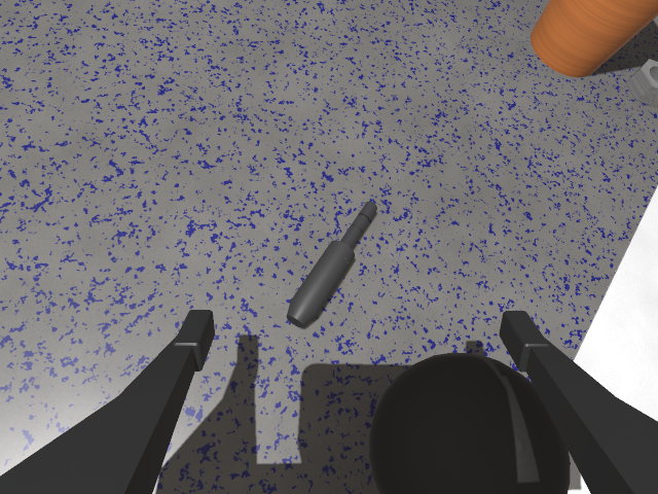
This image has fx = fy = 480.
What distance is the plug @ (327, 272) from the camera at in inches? ~8.2in
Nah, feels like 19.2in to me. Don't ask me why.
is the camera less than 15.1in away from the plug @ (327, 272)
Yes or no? Yes
